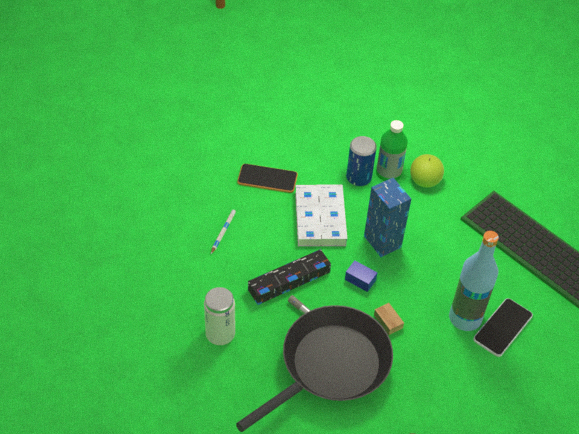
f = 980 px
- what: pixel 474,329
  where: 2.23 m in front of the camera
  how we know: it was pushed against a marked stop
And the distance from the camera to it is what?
2.23 m
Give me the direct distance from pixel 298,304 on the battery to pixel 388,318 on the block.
approx. 0.21 m
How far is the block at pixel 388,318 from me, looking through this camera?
approx. 2.21 m
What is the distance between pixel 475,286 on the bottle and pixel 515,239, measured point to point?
approx. 0.33 m
